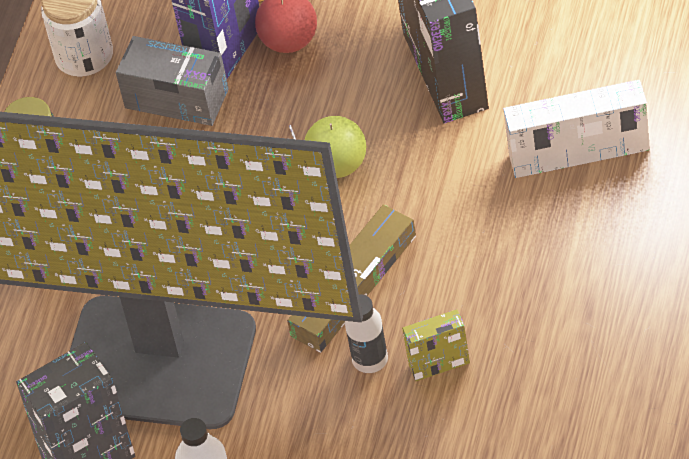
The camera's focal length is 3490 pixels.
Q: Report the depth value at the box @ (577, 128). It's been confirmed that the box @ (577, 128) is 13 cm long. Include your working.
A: Real span: about 13.0 cm, as given
Endpoints: (508, 143), (646, 114)
Apparent span = sqrt((646 - 508)^2 + (143 - 114)^2) = 141 px
Distance from the camera = focal length * real span / apparent span = 3490 * 13.0 / 141 = 321.8 cm
